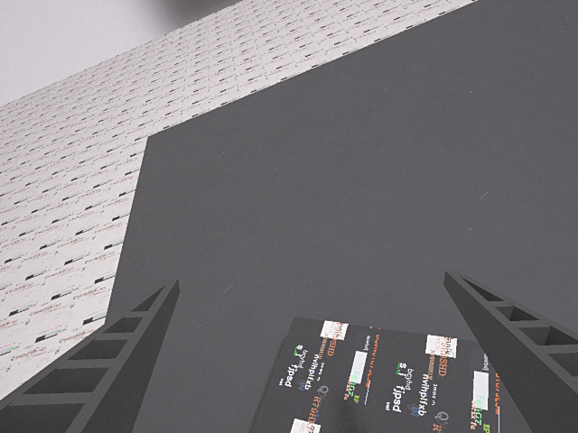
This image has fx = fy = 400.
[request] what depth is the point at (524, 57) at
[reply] 419 millimeters
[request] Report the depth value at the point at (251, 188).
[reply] 415 millimeters
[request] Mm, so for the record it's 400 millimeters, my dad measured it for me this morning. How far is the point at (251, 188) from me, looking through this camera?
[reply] 400 millimeters
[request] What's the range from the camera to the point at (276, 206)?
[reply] 366 millimeters
